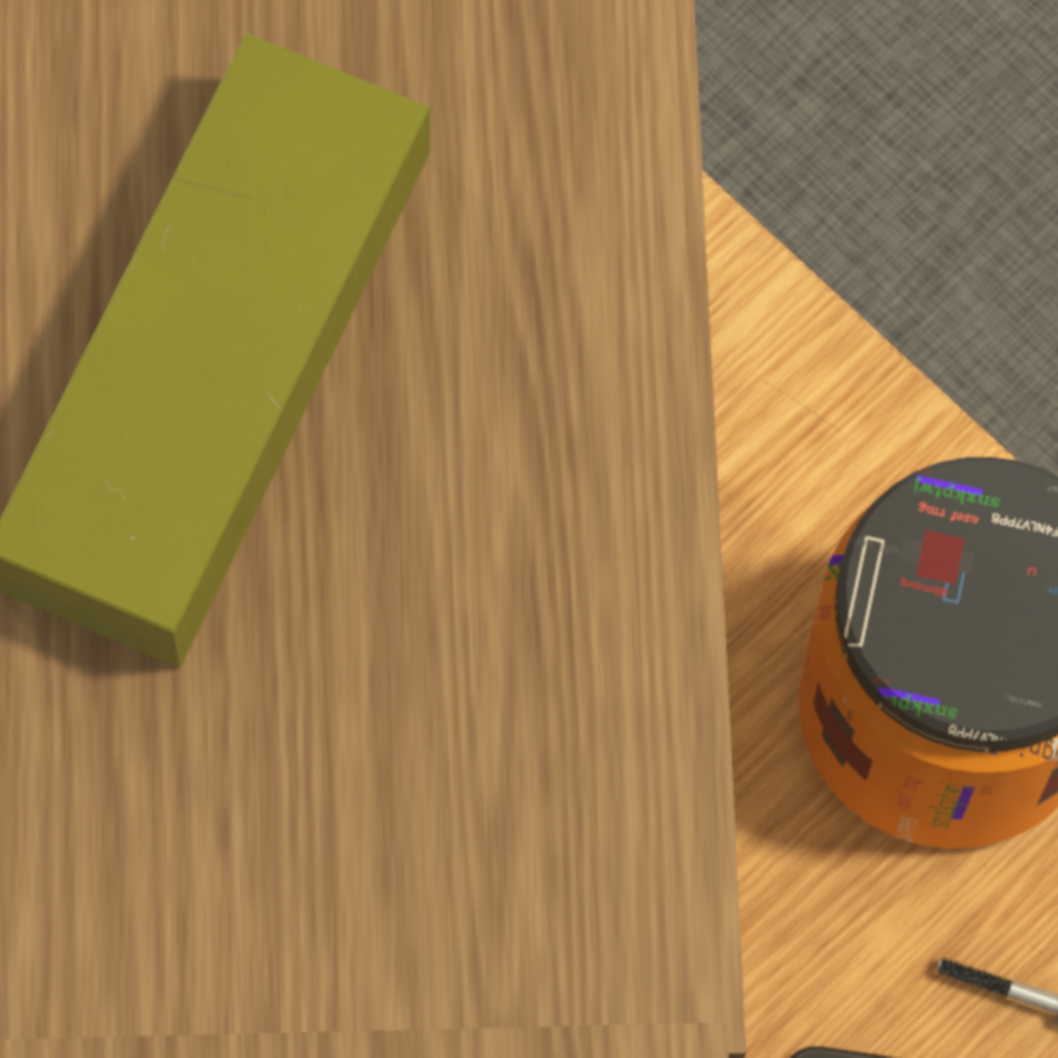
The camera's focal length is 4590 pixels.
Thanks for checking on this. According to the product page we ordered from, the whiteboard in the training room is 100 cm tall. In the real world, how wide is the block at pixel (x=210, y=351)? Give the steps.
Depth ≈ 89.3 cm
Edge pixels: (111, 299), (311, 396)
Size in the image = √((311 - 111)² + (396 - 299)²) = 222 px
Actual size = depth · size in the image / focal length = 89.3 · 222 / 4590 = 4.3 cm
